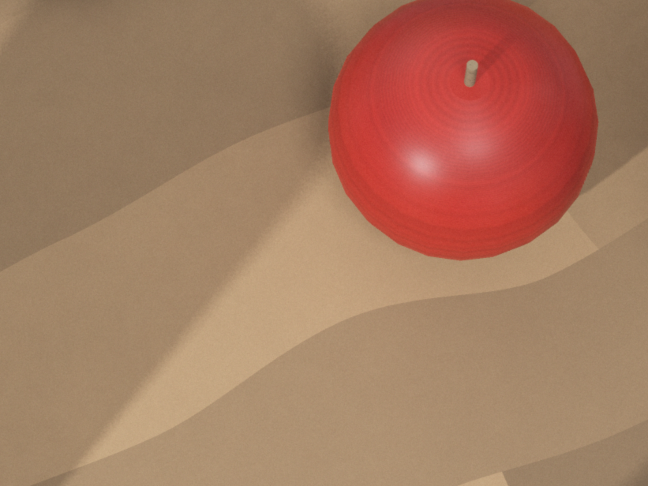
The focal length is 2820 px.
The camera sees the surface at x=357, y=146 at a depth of 64 centimetres.
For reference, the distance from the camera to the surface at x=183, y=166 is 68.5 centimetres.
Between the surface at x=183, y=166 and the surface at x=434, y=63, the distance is 8.2 centimetres.
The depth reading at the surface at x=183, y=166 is 68.5 centimetres.
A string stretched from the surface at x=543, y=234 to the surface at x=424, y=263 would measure 3 centimetres.
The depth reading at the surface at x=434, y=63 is 63.3 centimetres.
